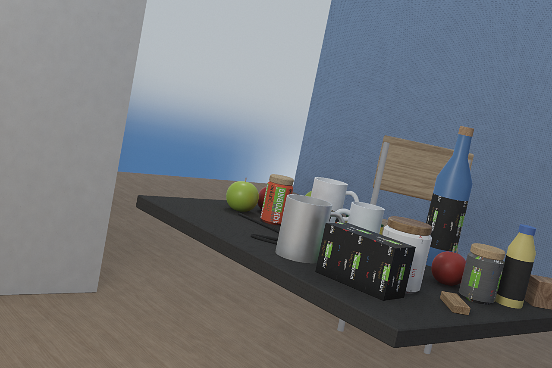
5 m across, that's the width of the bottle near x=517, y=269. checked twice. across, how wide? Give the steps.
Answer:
5 m can't be right, so I'll go by the picture.
Distance from the camera ≈ 143.7 cm
Edge pixels: (504, 262), (531, 269)
Apparent span = √((531 − 504)² + (269 − 262)²) = 28 px
Focal length ≈ 780 px
Actual span = distance from the camera × apparent span ÷ focal length = 143.7 × 28 ÷ 780 = 5.2 cm
